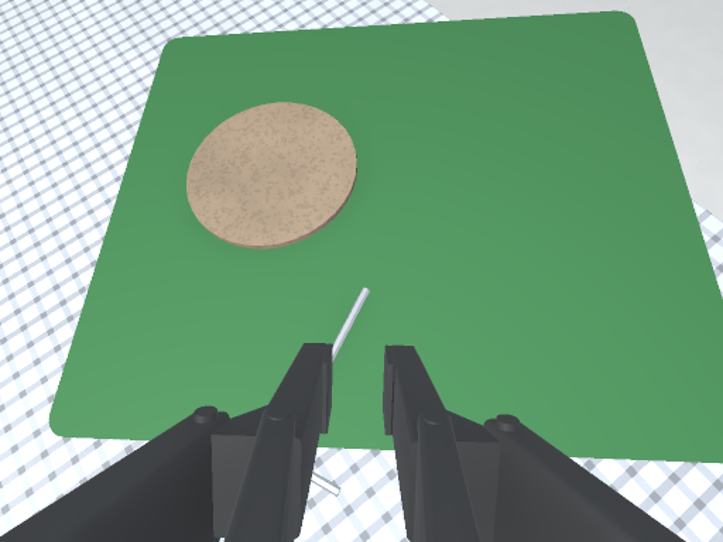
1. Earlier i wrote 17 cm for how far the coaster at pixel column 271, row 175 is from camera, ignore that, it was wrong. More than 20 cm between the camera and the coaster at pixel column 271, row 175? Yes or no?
Yes.
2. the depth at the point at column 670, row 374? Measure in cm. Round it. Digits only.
18
